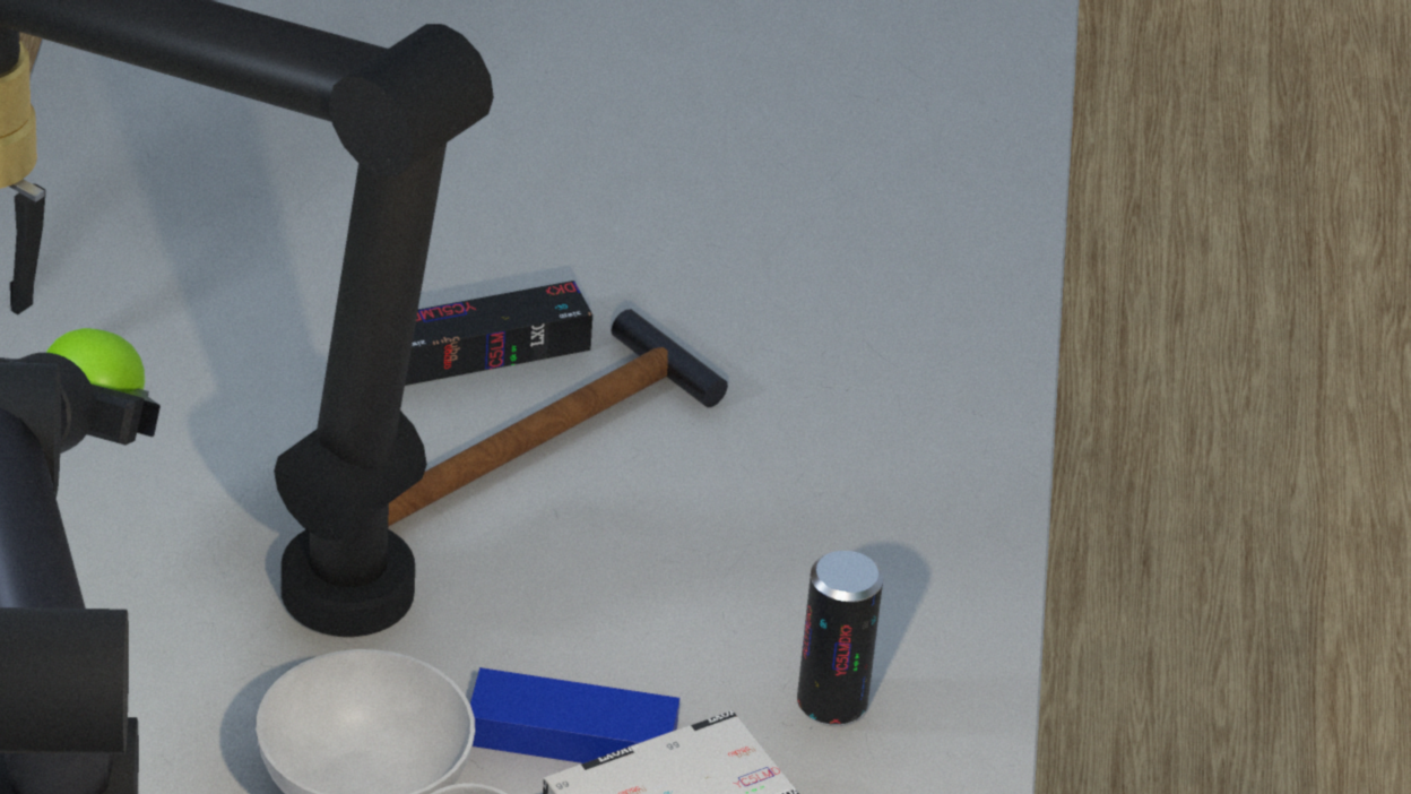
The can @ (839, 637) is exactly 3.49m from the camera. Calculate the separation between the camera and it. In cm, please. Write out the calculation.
Depth ≈ 349.0 cm (your figure)
So the depth is 349.0 cm.
